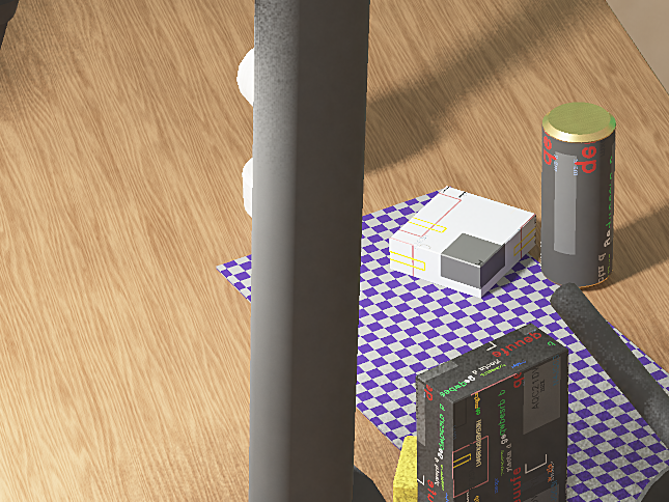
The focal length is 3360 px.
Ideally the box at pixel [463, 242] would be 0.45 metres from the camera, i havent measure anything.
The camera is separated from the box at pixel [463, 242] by 2.49 metres.
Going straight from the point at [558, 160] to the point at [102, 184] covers 0.4 metres.
